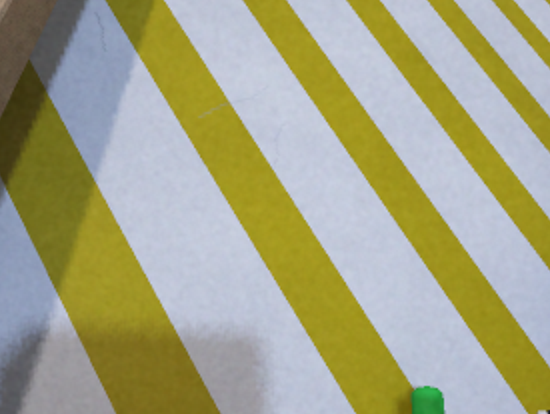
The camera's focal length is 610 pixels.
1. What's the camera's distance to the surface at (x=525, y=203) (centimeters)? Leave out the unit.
23.1
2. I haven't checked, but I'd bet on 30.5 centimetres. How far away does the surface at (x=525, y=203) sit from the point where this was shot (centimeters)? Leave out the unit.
23.1
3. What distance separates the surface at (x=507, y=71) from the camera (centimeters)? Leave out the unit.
27.6
